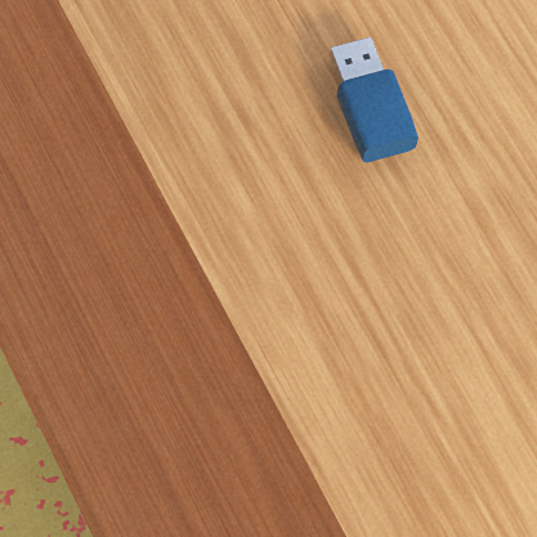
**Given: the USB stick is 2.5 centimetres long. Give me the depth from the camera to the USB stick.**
approx. 53.1 centimetres

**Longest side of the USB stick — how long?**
2.5 centimetres

